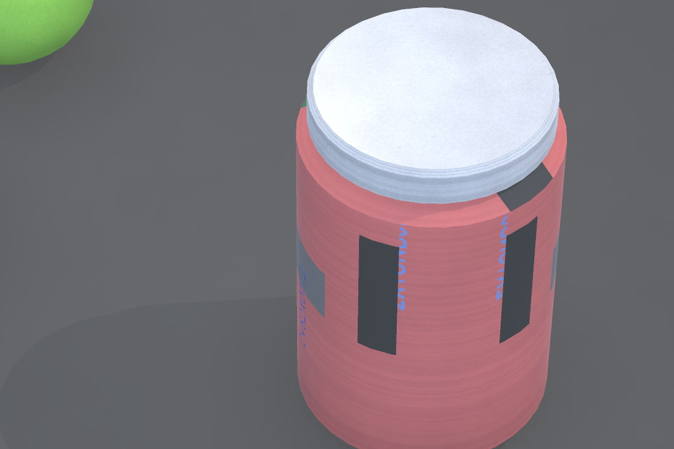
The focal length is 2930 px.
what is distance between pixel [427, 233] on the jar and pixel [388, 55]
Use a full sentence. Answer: Taking depth into account, pixel [427, 233] on the jar and pixel [388, 55] are 0.063 metres apart.
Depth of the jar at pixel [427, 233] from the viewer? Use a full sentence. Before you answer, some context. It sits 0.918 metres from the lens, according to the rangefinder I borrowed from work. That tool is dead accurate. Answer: Along the camera's viewing axis, the jar at pixel [427, 233] is 0.918 metres out.
